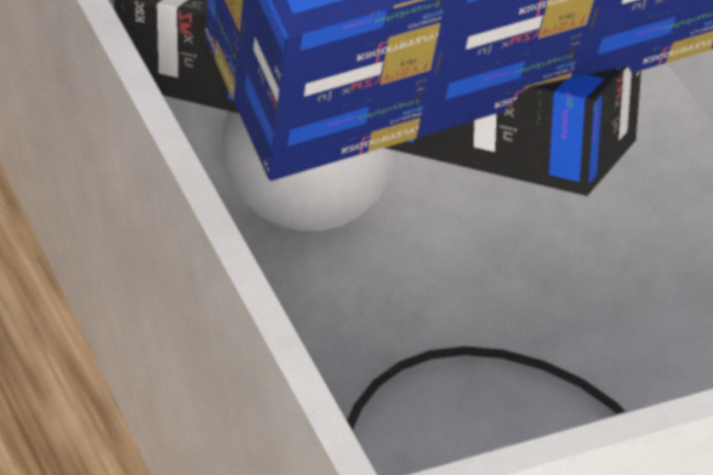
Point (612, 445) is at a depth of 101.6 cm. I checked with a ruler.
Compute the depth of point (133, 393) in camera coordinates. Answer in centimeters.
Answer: 131
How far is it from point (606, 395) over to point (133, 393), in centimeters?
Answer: 24.7
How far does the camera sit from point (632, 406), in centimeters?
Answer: 135.8
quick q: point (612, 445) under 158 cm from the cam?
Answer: yes
